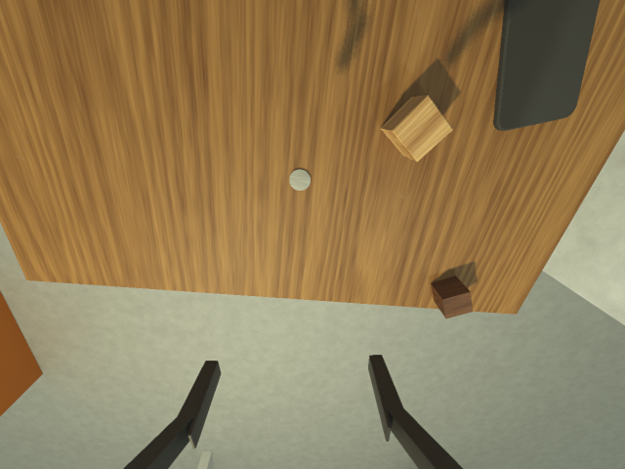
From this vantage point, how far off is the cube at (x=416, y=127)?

8.6 inches.

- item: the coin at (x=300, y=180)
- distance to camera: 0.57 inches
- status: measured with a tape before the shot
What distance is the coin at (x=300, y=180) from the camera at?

That 0.57 inches doesn't fit this picture. I'd estimate 10.7 inches.

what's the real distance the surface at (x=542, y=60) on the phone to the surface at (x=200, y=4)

11.7 inches.

